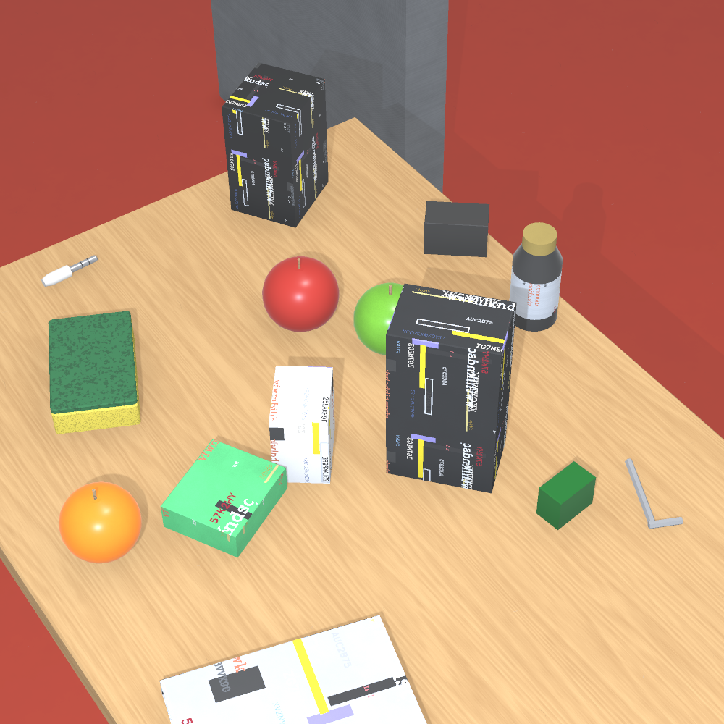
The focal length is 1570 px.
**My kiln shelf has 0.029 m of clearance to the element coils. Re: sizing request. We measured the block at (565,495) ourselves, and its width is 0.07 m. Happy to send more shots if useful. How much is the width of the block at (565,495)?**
0.07 m.

